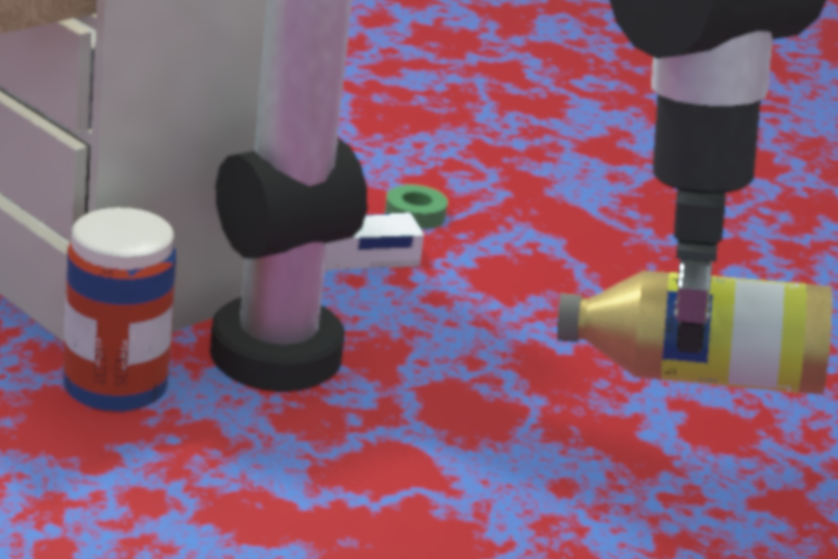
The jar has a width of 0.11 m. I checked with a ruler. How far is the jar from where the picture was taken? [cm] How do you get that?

Actual size ≈ 11.0 cm, as given
Opposite edges: (66, 307), (172, 313)
Apparent size = √((172 − 66)² + (313 − 307)²) = 106 px
Focal length ≈ 1820 px
Depth = focal length × actual size / apparent size = 1820 × 11.0 / 106 = 188.9 cm
